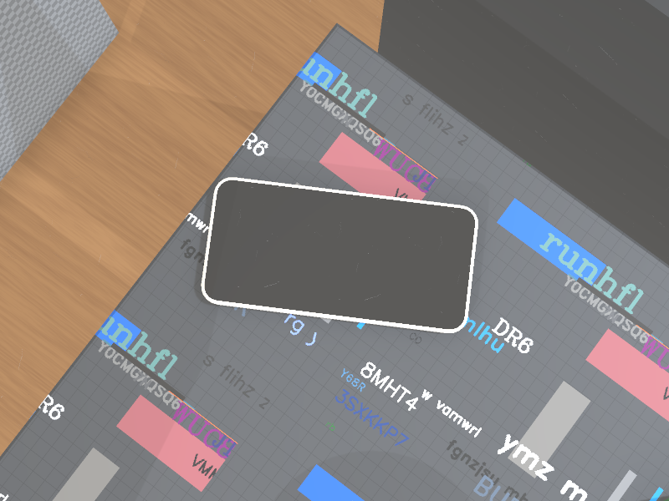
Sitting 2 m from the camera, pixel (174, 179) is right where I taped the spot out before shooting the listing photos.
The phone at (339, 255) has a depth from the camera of 0.96 m.
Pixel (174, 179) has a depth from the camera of 2 m.
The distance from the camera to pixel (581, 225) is 0.97 m.
